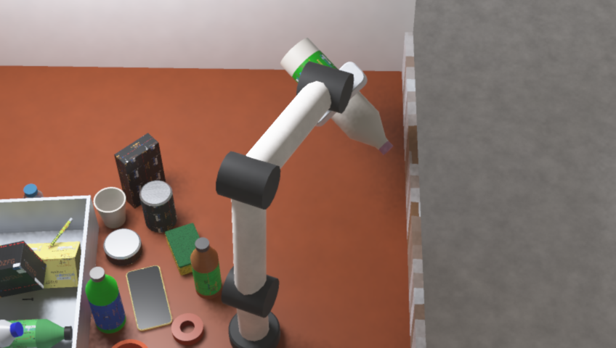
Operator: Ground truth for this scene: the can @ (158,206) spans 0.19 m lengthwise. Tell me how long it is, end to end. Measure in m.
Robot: 0.19 m
